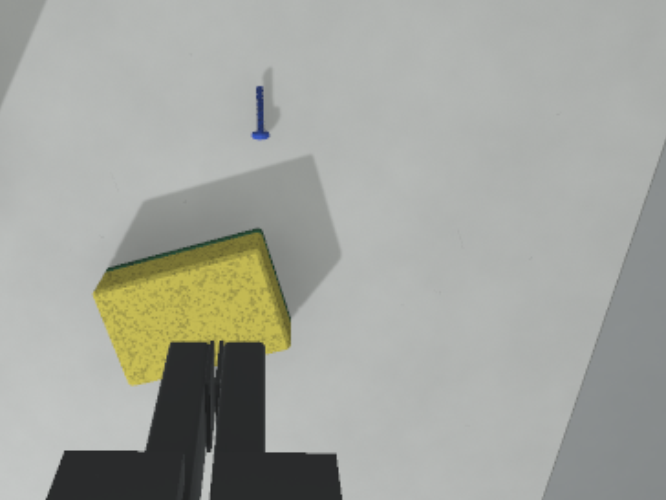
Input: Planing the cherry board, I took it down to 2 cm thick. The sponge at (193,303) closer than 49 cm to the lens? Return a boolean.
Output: True
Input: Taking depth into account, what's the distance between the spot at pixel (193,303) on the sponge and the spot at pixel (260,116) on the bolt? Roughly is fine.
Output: 11 cm
